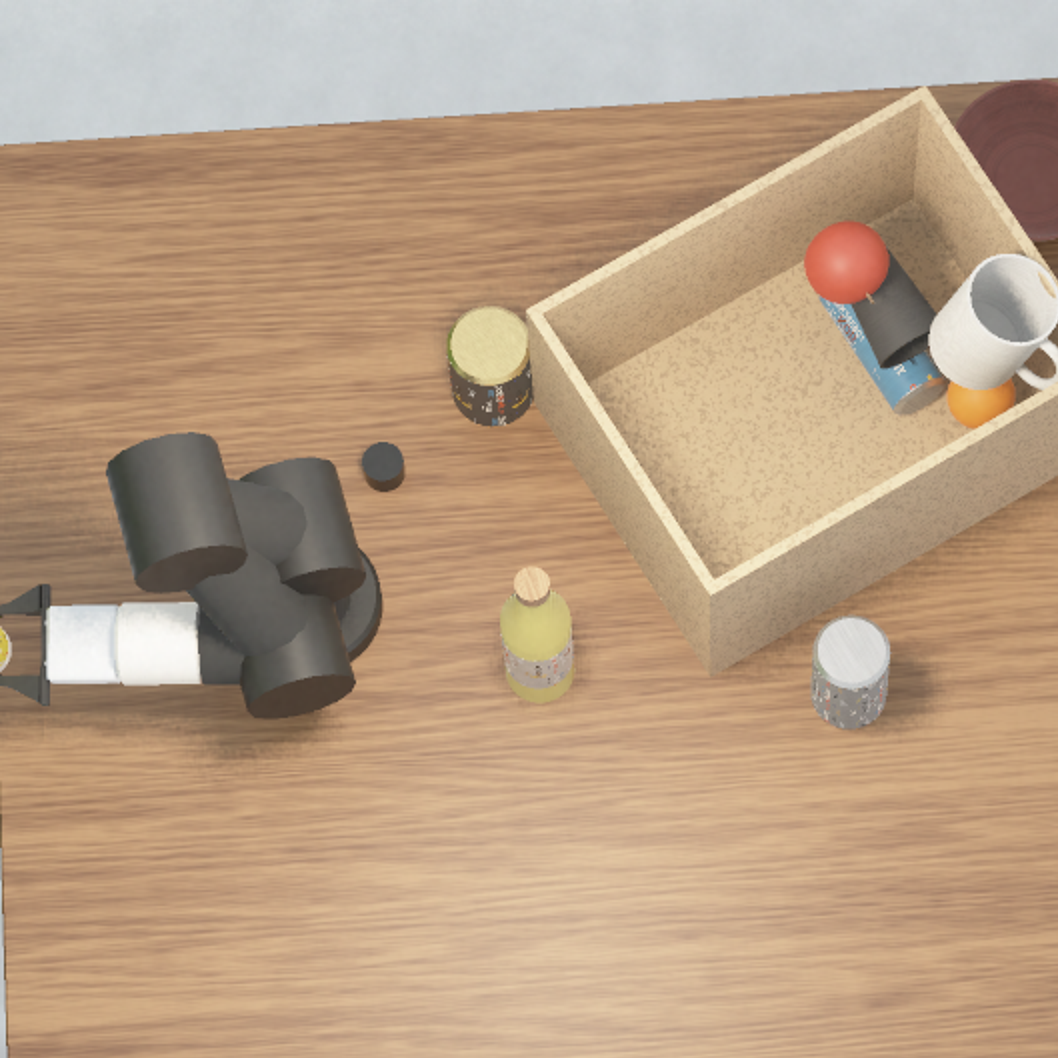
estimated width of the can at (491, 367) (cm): 7
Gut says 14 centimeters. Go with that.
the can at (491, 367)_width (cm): 7
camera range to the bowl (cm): 498
